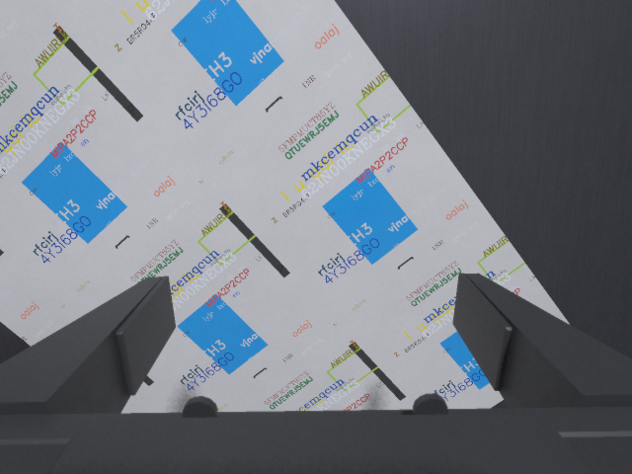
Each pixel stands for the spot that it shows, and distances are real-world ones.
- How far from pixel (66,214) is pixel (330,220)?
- 11.7 cm
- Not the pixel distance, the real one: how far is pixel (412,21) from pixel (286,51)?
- 5.1 cm
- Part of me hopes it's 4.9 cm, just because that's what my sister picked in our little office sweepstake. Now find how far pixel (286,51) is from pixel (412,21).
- 5.1 cm
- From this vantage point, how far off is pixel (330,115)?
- 16.4 cm
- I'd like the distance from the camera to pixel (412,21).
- 15.5 cm
